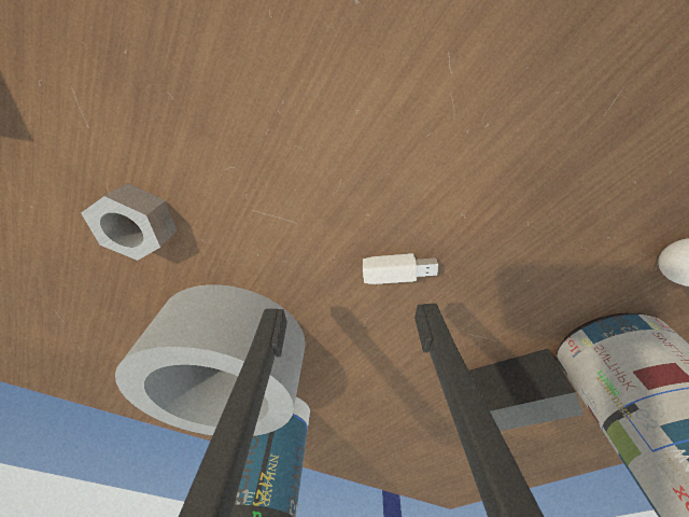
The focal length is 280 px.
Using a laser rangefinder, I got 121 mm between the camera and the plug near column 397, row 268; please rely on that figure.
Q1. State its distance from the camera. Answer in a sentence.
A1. The z-distance from the camera to the plug near column 397, row 268 is 121 mm.

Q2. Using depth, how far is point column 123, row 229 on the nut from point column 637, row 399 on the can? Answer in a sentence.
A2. The direct distance between point column 123, row 229 on the nut and point column 637, row 399 on the can works out to 228 mm.

